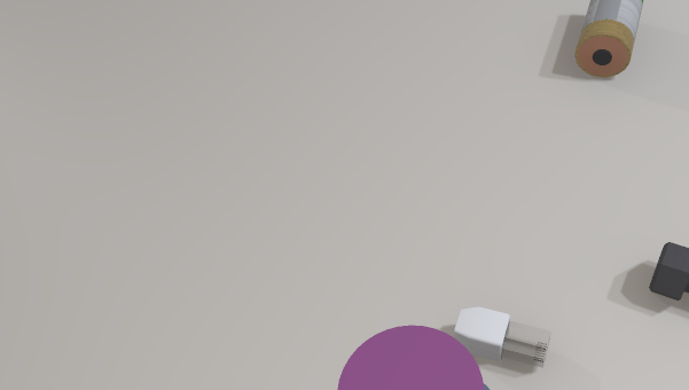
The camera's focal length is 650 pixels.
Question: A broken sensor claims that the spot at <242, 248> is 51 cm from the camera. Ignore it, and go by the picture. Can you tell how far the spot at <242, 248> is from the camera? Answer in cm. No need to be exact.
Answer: about 29 cm

